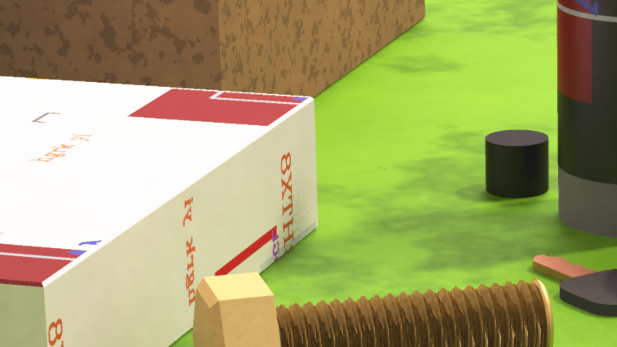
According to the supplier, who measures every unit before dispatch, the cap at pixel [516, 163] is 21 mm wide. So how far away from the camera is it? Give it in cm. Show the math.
Actual size ≈ 2.1 cm (as stated)
Edge pixels: (486, 164), (548, 163)
Apparent size = √((548 - 486)² + (164 - 163)²) = 62 px
Focal length ≈ 3140 px
Depth = focal length × actual size / apparent size = 3140 × 2.1 / 62 = 106.4 cm
